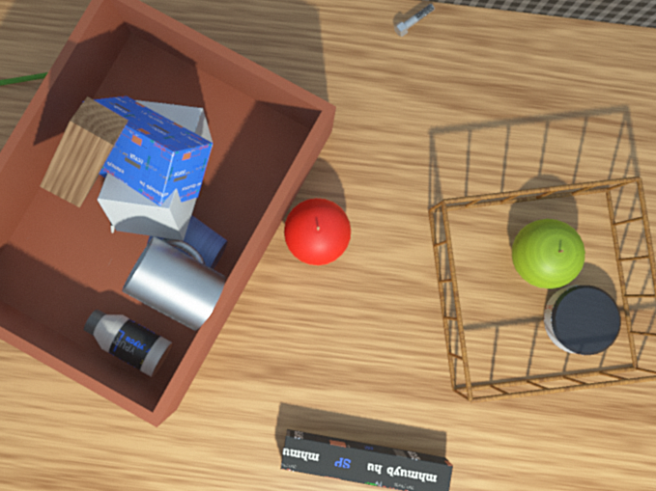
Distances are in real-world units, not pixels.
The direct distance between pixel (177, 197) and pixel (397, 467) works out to 403 mm.
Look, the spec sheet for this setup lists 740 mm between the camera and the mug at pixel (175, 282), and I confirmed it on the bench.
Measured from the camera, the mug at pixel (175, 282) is 740 mm away.
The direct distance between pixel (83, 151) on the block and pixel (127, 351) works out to 249 mm.
